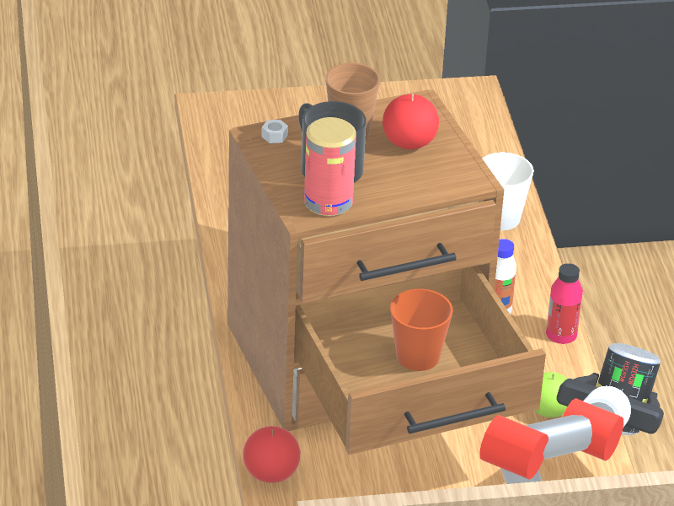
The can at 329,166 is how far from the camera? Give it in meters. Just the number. 3.22
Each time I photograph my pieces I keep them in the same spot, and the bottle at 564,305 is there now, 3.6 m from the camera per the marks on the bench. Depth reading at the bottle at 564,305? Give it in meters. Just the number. 3.6
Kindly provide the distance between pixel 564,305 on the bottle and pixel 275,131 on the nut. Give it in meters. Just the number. 0.53
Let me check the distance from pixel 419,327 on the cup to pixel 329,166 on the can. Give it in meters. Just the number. 0.32
